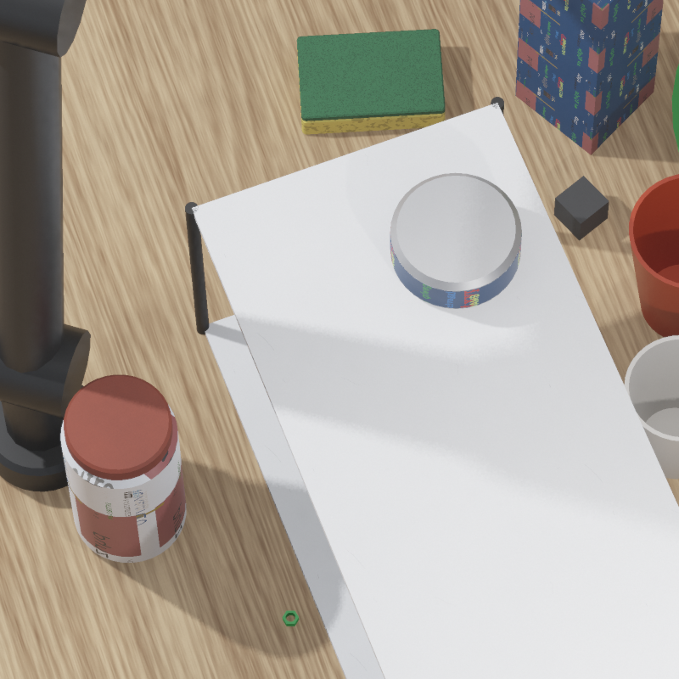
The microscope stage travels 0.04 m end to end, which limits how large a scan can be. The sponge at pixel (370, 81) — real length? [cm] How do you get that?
Distance from the camera ≈ 321.0 cm
Edges: (299, 85), (442, 77)
Apparent span = sqrt((442 - 299)^2 + (85 - 77)^2) = 143 px
Focal length ≈ 4570 px
Physical span = distance from the camera * apparent span / focal length = 321.0 * 143 / 4570 = 10.0 cm
